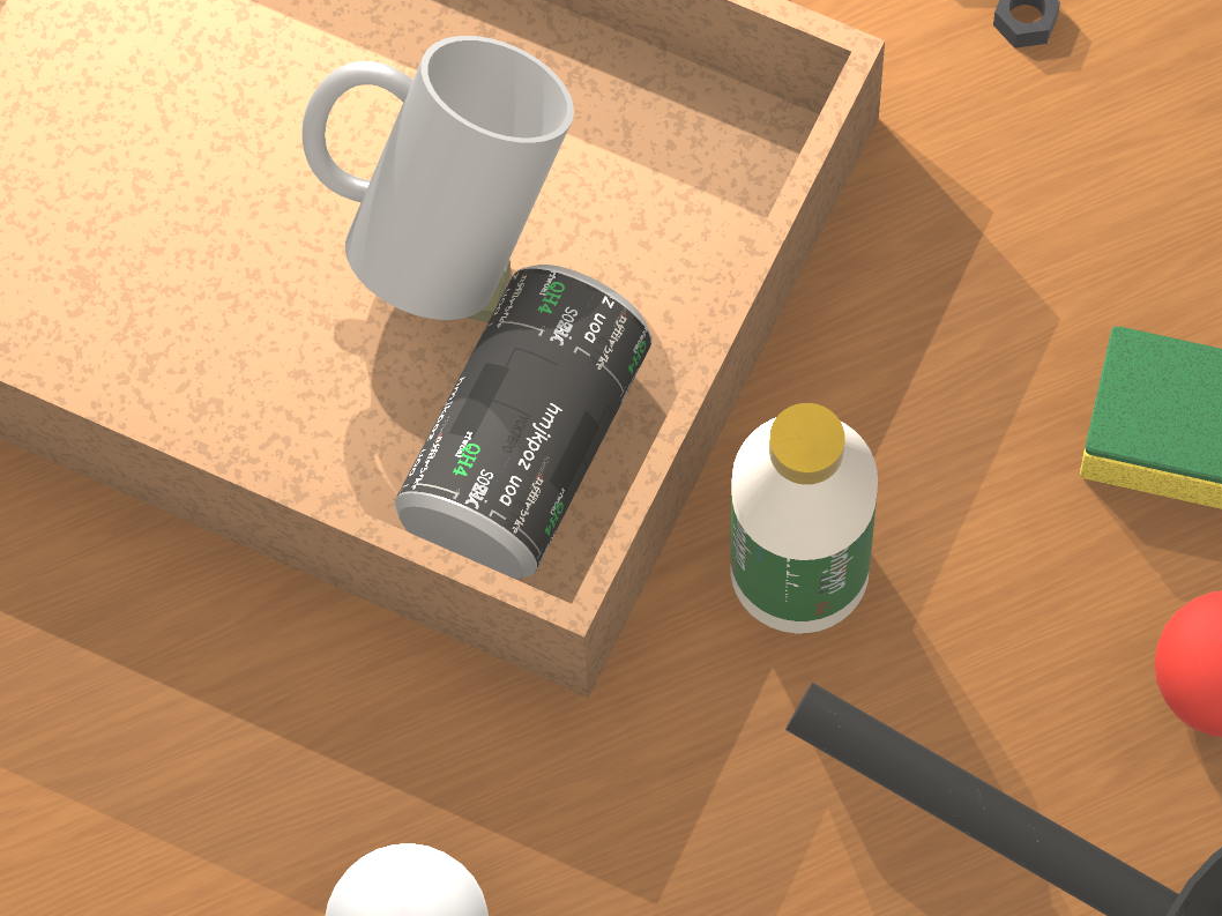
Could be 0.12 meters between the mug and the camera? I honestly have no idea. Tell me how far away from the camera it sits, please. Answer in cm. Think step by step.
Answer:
Real span ~ 10.4 cm
Endpoints: (306, 109), (530, 211)
Apparent span = sqrt((530 - 306)**2 + (211 - 109)**2) = 246 px
Focal length ~ 4720 px
Distance = focal length * real span / apparent span = 4720 * 10.4 / 246 = 199.5 cm
